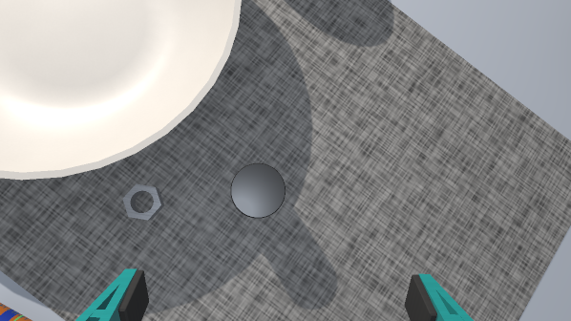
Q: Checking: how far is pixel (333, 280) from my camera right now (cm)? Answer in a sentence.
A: The depth of pixel (333, 280) is 18.9 centimetres.
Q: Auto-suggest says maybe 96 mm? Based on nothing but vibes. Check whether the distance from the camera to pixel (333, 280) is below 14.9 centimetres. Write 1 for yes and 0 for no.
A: 0
